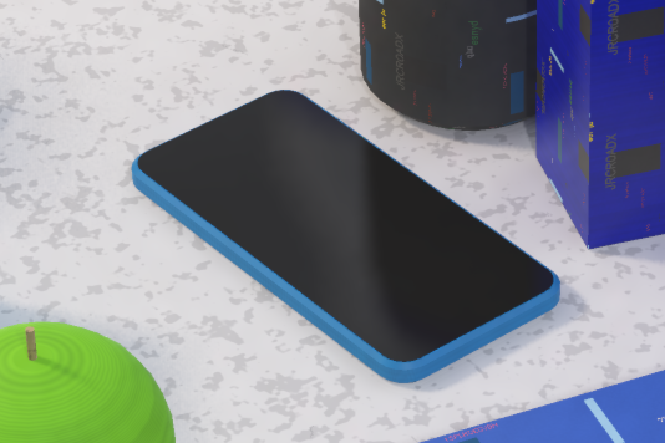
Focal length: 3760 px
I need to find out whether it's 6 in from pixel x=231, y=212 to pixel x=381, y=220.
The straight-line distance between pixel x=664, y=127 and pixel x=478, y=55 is 3 in.
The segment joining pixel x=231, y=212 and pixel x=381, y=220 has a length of 2 in.
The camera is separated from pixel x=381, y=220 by 47 in.
